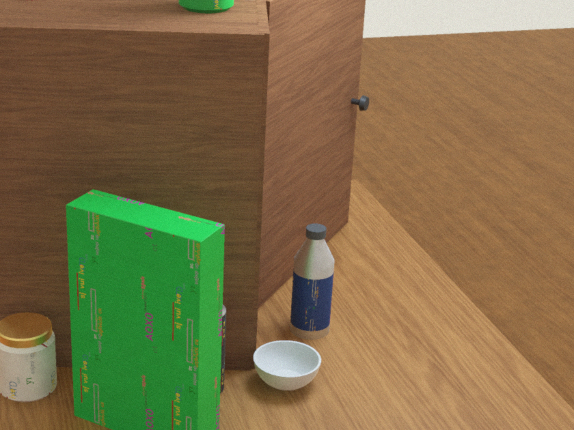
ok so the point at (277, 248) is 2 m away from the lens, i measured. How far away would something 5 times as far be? 10 m
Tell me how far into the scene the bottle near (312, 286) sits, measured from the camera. around 1.86 m
